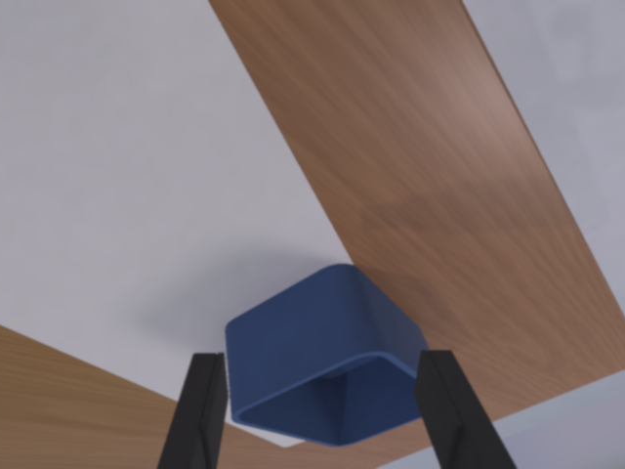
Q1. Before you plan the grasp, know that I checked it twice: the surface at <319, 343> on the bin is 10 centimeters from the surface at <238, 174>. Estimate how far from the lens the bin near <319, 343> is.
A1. The camera is 21 centimeters from the bin near <319, 343>.

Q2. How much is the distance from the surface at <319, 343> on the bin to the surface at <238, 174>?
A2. You said it's 10 centimeters.

